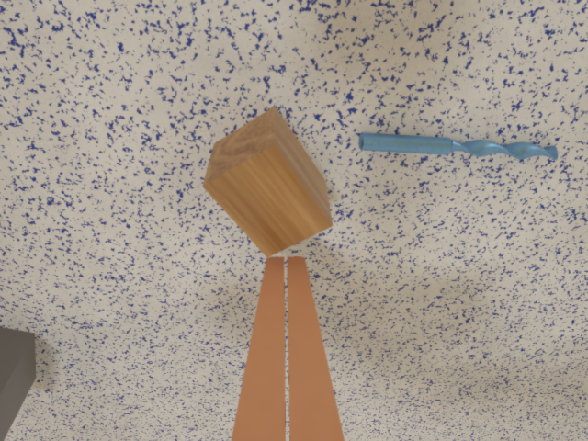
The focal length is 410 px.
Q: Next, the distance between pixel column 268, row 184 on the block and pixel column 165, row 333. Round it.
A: roughly 14 cm
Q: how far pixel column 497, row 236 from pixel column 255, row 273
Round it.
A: The distance is about 12 cm.
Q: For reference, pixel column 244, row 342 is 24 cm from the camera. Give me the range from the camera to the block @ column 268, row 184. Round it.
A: The camera is 14 cm from the block @ column 268, row 184.
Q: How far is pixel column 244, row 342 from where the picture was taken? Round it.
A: That's given as 24 cm.
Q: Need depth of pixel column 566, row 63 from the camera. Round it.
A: Depth: 15 cm.
